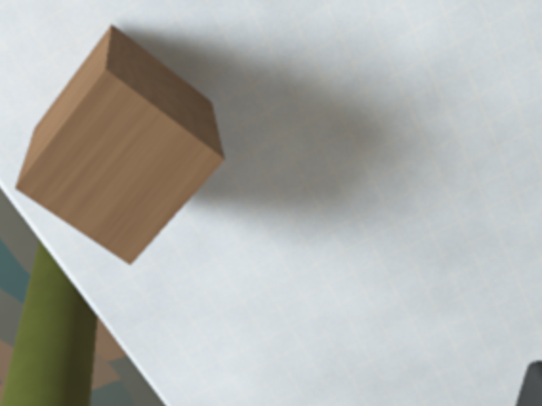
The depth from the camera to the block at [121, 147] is 0.2 metres.
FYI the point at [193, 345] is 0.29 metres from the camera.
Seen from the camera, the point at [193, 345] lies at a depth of 0.29 metres.
